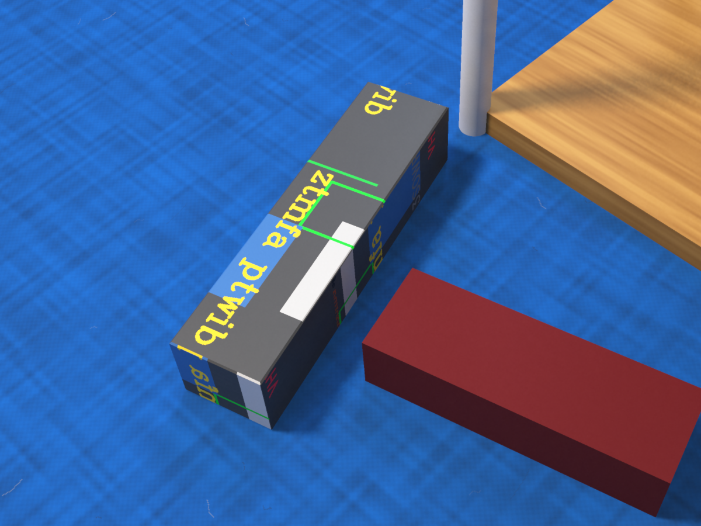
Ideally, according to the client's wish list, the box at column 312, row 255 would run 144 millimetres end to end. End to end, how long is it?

about 180 millimetres

